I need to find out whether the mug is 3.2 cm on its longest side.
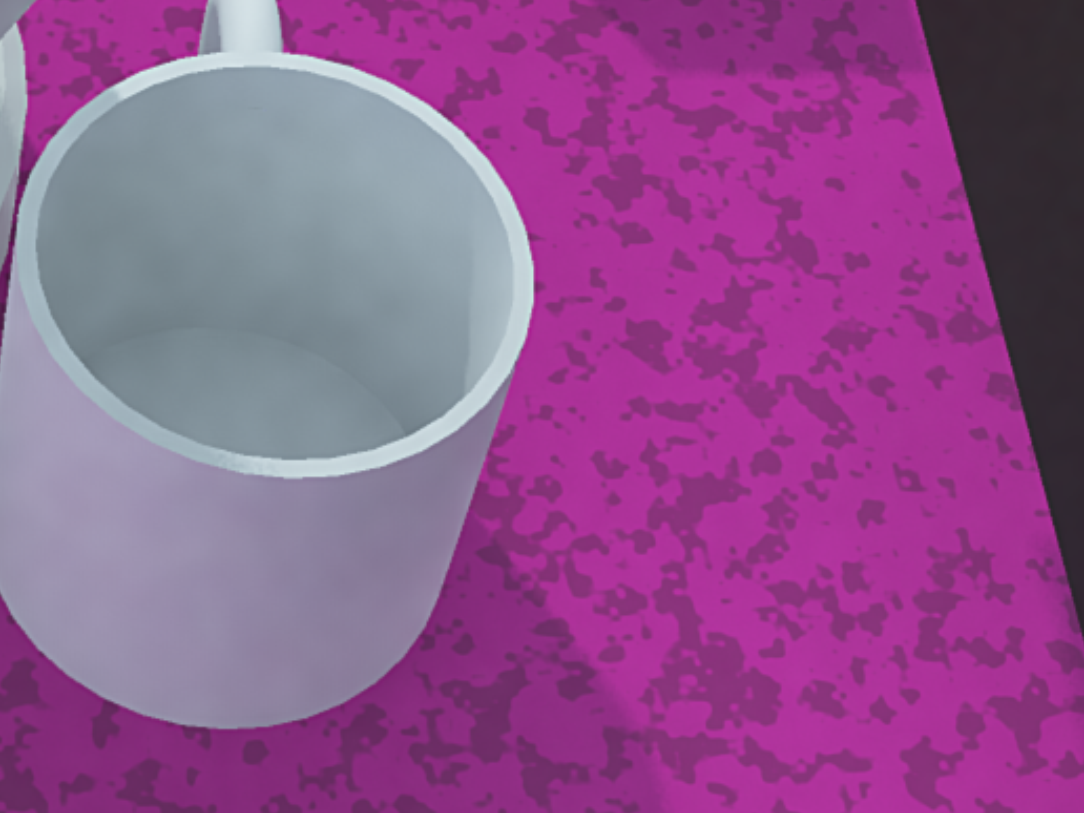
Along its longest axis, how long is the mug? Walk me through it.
Distance from the camera: about 56.6 cm
Edge pixels: (127, 707), (341, 65)
Size in pixels = sqrt((341 - 127)^2 + (707 - 65)^2) = 677 px
Focal length: about 3580 px
True size = distance from the camera * size in pixels / focal length = 56.6 * 677 / 3580 = 10.7 cm
